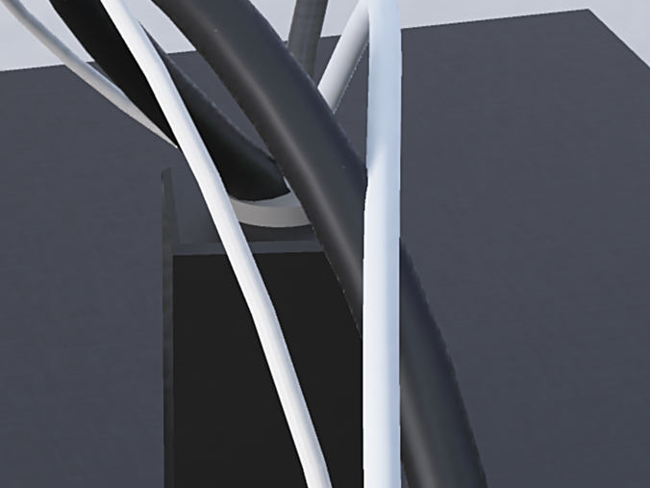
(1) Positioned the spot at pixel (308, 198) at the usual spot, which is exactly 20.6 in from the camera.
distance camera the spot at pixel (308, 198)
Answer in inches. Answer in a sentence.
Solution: That's given as 20.6 in.
